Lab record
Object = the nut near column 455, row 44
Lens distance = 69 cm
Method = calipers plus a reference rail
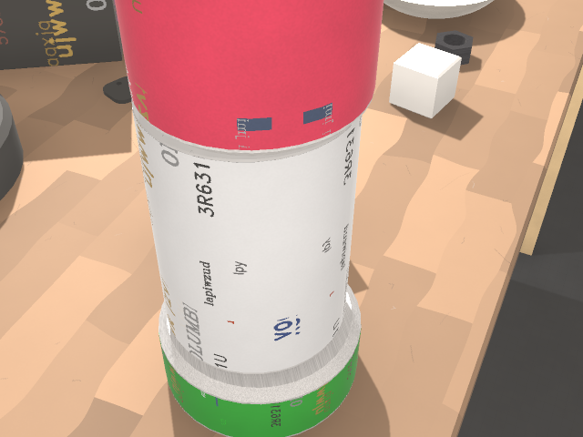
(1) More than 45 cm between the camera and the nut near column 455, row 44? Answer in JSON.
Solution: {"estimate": true}
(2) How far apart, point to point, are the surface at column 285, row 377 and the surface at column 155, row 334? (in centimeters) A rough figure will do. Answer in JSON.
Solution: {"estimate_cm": 11}
